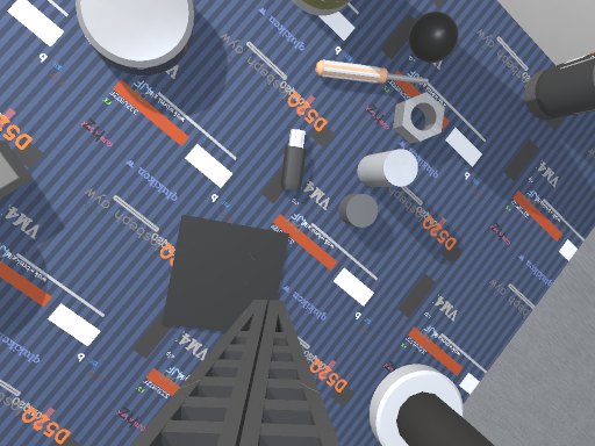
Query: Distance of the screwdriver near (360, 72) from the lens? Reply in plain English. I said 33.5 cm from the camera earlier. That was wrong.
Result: About 42.2 cm.
